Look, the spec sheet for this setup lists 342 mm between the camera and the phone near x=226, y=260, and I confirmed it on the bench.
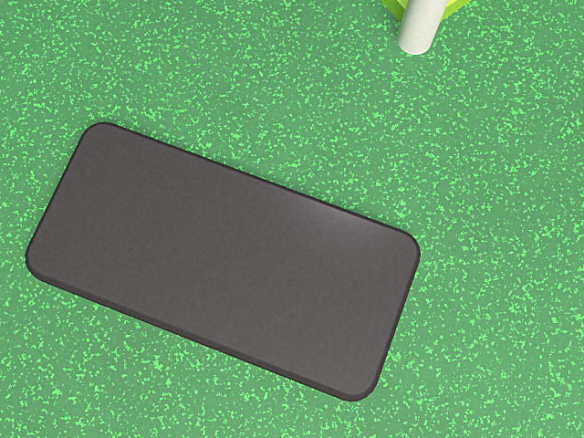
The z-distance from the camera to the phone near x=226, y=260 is 342 mm.
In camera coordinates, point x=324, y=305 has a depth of 338 mm.
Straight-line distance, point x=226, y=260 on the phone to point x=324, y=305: 43 mm.
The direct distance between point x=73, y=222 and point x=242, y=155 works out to 76 mm.
